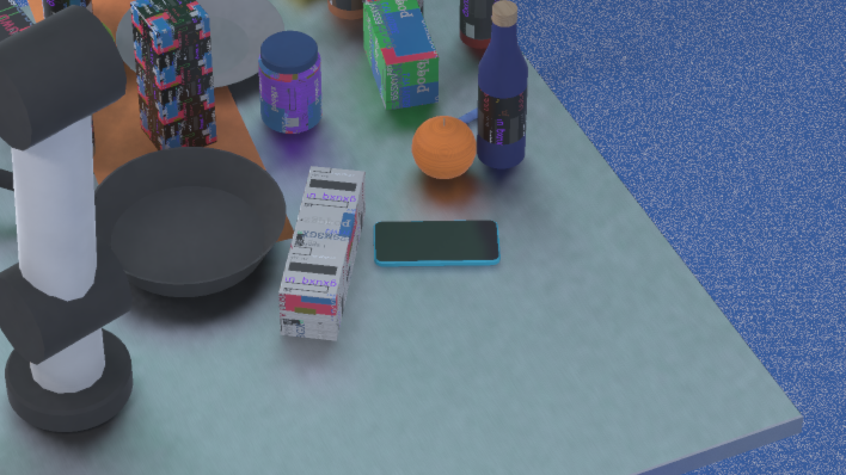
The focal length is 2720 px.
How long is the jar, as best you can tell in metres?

0.13

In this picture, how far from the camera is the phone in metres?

3.24

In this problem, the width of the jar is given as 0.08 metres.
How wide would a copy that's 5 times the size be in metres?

0.4

